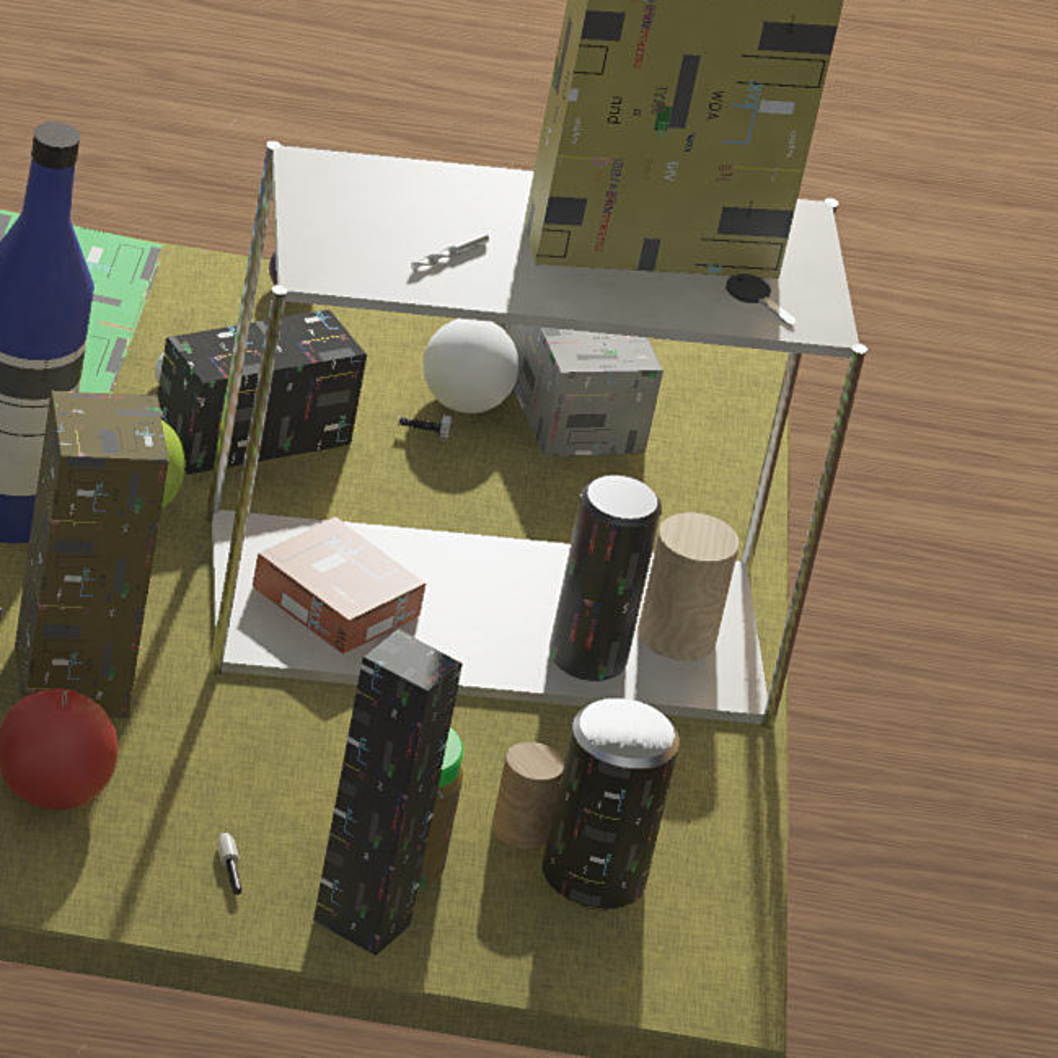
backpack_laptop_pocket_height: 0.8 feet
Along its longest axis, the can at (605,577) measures 0.5 feet.
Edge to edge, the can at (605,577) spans 0.2 feet.
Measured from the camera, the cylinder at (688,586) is 11.8 feet away.
